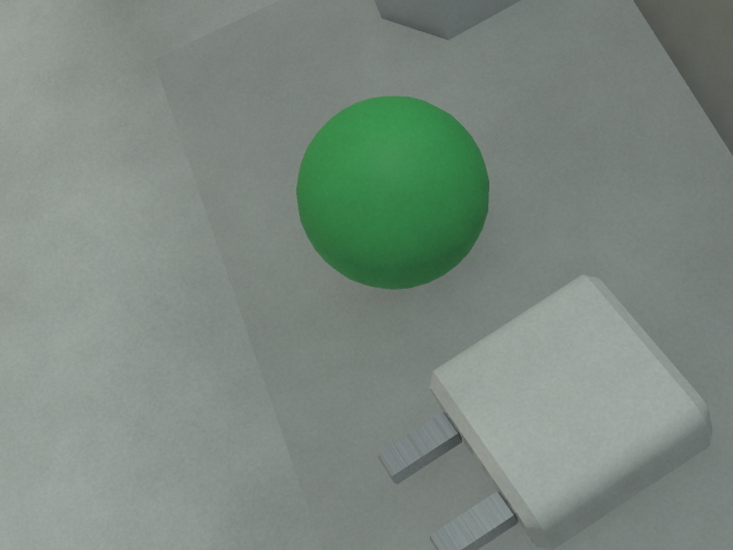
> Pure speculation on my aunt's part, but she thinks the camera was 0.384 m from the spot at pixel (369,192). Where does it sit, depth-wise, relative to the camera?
It's about 0.278 m away.
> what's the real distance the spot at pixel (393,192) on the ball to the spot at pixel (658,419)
0.071 m or so.
